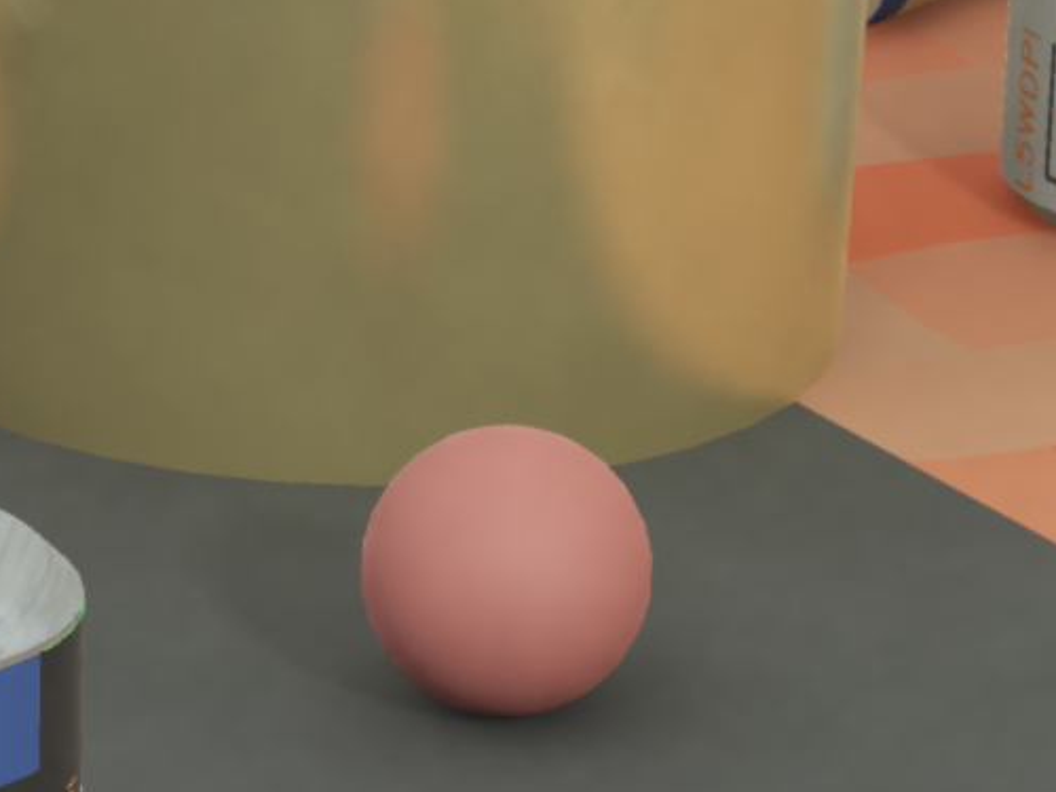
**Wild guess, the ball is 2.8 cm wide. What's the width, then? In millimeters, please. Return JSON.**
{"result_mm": 42}

